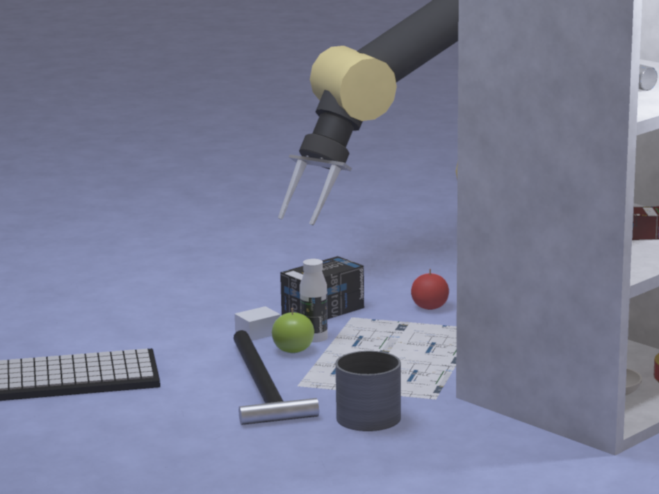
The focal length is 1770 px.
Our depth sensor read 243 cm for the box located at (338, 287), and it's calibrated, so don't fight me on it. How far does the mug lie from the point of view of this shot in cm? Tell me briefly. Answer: 206 cm.
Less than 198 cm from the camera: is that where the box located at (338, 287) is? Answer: no
